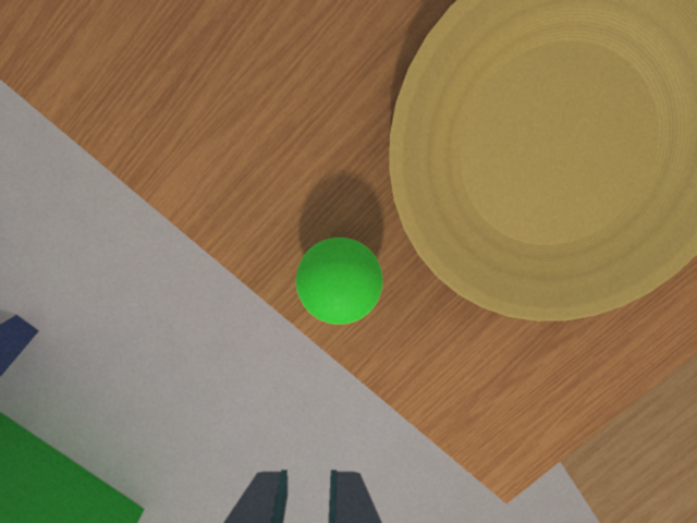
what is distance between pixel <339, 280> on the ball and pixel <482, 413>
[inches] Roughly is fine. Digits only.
7
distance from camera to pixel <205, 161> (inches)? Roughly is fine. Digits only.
12
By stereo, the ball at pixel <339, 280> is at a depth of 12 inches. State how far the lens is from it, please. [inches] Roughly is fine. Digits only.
12
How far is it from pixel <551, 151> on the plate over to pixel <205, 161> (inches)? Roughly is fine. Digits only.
10
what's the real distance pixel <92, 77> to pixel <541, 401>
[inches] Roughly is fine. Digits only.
17
